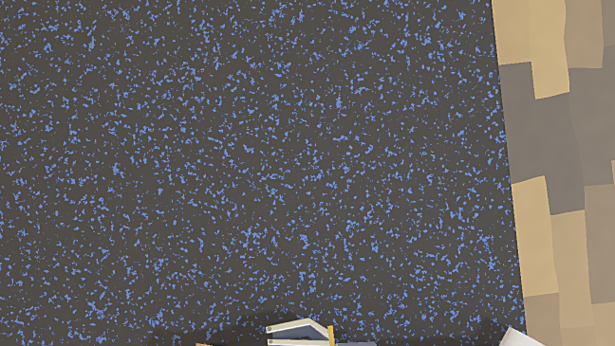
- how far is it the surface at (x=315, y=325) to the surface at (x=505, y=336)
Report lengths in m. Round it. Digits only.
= 0.2
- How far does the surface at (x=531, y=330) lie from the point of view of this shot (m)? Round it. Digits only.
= 3.7
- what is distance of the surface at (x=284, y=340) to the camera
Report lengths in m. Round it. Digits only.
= 3
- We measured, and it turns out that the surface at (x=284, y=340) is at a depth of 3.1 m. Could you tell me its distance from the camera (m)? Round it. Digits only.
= 3.1
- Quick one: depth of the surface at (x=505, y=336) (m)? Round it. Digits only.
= 3.1
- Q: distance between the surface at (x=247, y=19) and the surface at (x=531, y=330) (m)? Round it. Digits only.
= 0.8
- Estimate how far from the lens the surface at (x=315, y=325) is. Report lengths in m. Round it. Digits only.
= 3.1
